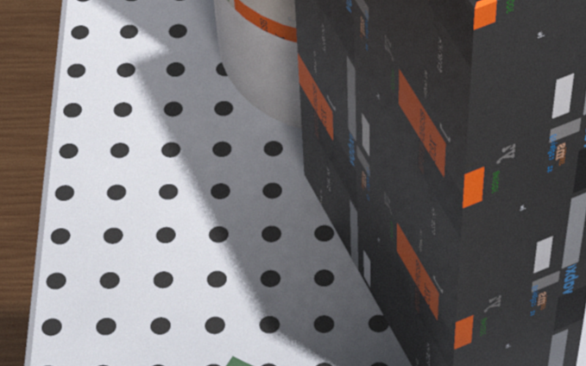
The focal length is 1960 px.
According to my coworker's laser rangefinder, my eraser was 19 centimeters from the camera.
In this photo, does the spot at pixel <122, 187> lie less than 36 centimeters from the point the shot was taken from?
no
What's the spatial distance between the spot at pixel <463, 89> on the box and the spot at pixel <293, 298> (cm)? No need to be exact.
16
